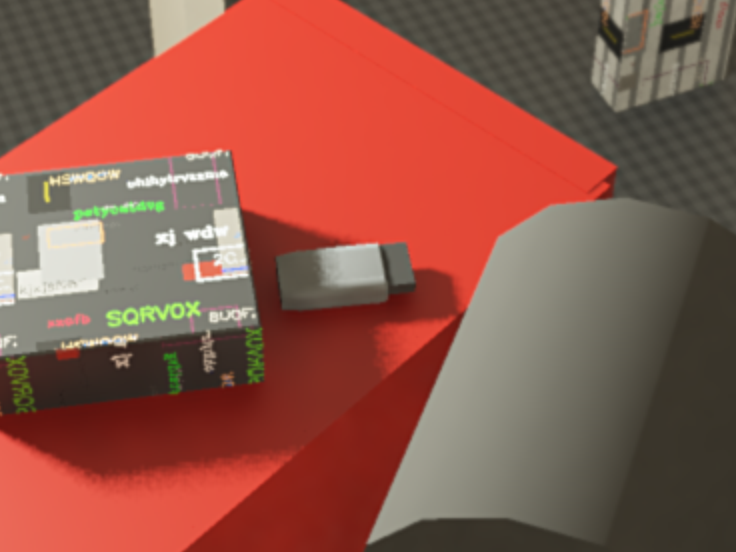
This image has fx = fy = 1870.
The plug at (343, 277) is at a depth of 59 cm.
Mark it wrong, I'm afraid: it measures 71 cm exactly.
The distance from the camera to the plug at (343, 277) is 71 cm.
